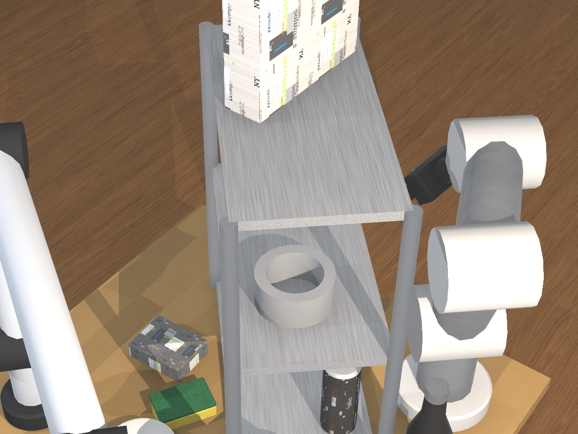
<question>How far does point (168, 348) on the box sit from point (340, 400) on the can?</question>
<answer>Straight line: 1 foot.</answer>
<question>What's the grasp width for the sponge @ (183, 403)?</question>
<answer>Somewhere near 0.2 feet.</answer>
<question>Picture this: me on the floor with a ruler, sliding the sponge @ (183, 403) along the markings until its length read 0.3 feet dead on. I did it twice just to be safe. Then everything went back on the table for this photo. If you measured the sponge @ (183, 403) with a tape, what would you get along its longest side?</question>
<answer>The answer is 0.3 feet.</answer>
